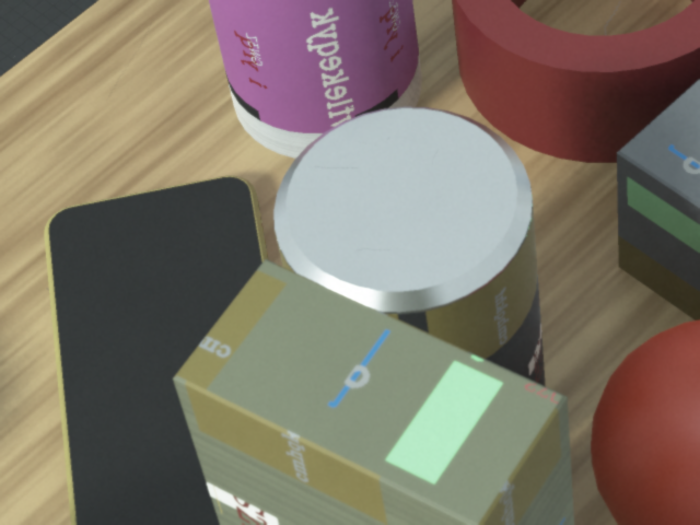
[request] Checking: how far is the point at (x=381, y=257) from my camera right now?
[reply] 59.4 cm.
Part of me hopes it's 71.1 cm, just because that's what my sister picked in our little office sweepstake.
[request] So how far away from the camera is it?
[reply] 59.4 cm.
